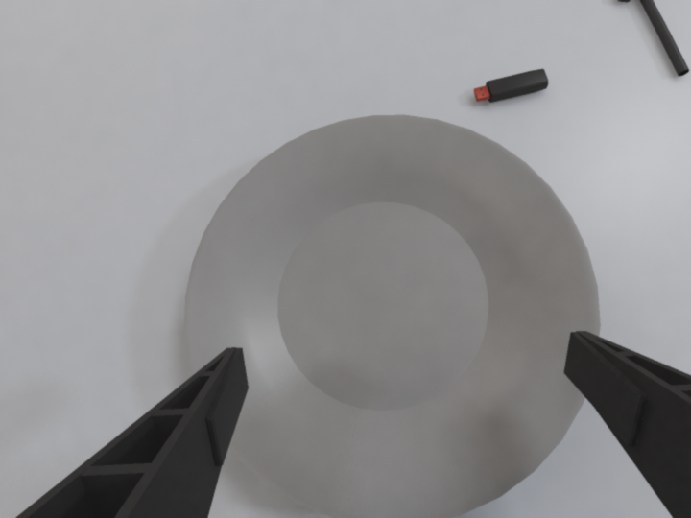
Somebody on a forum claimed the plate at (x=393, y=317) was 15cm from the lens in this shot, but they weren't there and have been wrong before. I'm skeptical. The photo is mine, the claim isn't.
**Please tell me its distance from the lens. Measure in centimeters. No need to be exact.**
about 19cm

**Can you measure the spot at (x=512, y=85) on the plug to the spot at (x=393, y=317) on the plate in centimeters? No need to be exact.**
about 14cm

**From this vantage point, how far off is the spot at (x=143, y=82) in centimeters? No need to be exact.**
about 26cm

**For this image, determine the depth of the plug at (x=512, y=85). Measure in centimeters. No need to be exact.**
about 21cm

